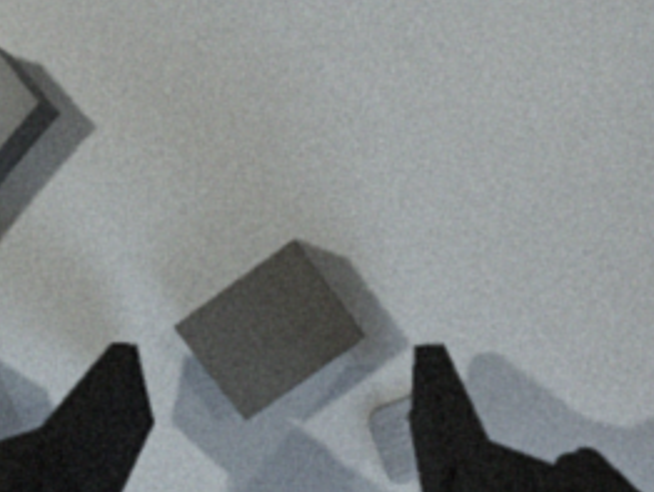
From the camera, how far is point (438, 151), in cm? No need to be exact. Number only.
14
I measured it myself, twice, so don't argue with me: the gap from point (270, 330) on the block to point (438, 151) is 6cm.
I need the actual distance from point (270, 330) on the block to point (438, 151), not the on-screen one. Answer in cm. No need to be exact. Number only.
6
